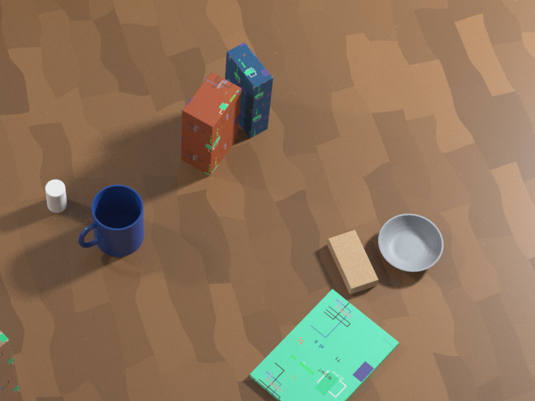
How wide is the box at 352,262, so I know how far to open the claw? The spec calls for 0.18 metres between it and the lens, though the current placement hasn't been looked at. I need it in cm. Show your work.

Depth ≈ 280.8 cm
Edges: (338, 268), (366, 255)
Size in the image = sqrt((366 - 338)^2 + (268 - 255)^2) = 31 px
Focal length ≈ 1590 px
True size = depth * size in the image / focal length = 280.8 * 31 / 1590 = 5.5 cm
